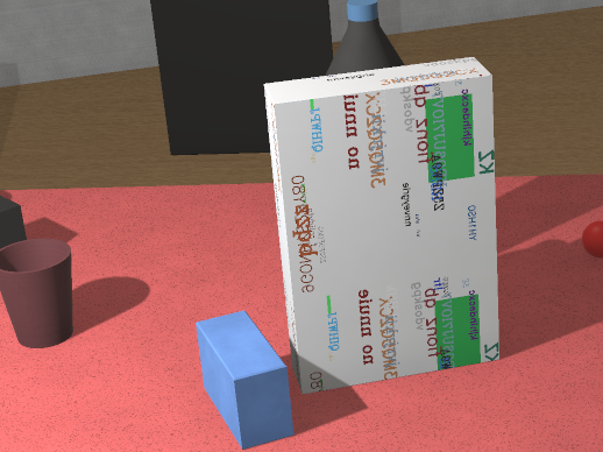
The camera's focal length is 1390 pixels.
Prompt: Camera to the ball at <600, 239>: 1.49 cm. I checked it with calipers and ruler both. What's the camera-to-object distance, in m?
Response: It looks closer to 1.49 metres, so I'd double-check that 1.49 cm.

